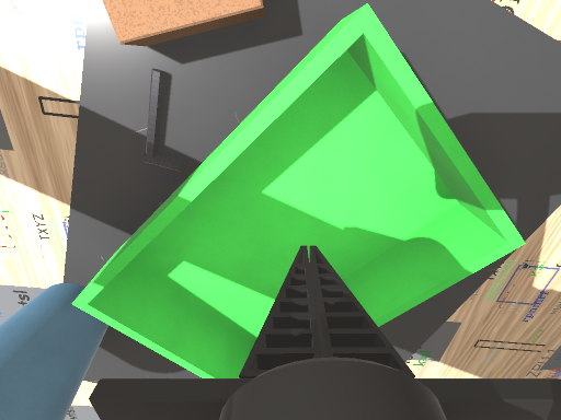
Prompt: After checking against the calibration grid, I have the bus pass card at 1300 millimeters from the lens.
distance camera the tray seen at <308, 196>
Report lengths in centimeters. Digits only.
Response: 17.5

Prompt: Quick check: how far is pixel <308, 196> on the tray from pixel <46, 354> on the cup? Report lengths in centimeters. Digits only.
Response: 17.7

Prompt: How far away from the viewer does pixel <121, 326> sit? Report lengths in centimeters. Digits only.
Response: 16.5

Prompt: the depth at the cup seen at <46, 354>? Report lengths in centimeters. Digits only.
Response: 16.4

